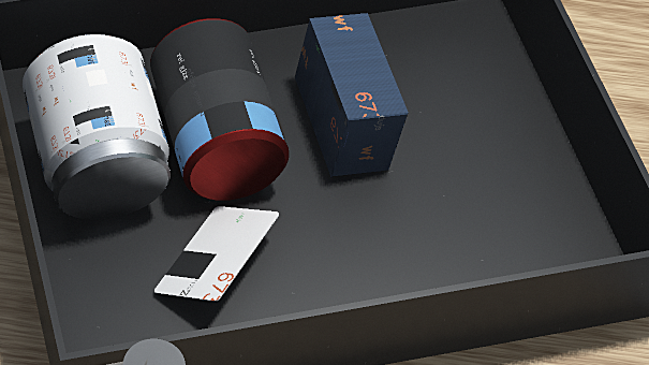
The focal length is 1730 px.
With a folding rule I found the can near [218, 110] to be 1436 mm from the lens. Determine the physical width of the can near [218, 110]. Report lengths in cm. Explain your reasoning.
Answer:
Depth = 143.6 cm (from the question)
Edge pixels: (167, 127), (268, 91)
Size in pixels = sqrt((268 - 167)^2 + (127 - 91)^2) = 107 px
Real size = depth * size in pixels / focal length = 143.6 * 107 / 1730 = 8.9 cm
